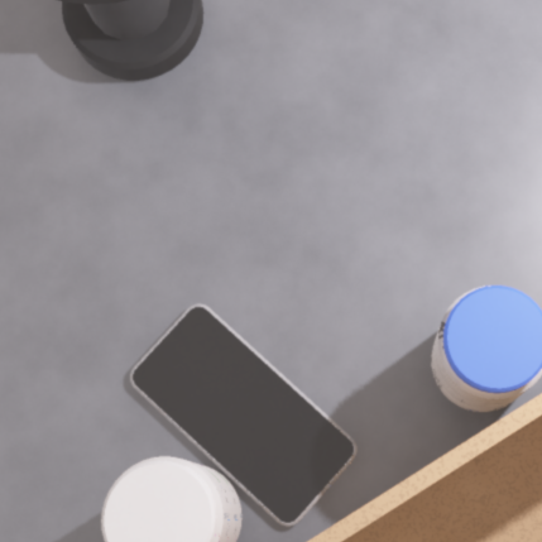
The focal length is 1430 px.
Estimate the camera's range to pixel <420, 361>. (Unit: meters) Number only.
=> 1.011
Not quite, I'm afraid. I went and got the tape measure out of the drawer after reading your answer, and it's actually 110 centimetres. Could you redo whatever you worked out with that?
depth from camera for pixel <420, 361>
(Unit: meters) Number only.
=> 1.1
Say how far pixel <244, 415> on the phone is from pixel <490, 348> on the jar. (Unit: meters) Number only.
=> 0.227
